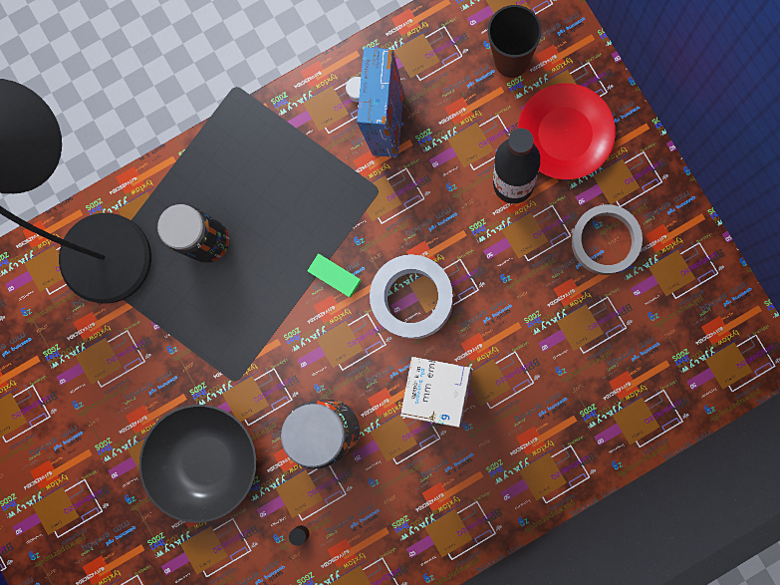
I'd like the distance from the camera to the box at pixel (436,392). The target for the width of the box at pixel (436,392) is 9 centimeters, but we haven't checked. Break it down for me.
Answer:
Real size: about 7.2 cm
Endpoints: (407, 386), (466, 397)
Apparent size = sqrt((466 - 407)^2 + (397 - 386)^2) = 60 px
Focal length: about 880 px
Distance from the camera = focal length * real size / apparent size = 880 * 7.2 / 60 = 105.6 cm
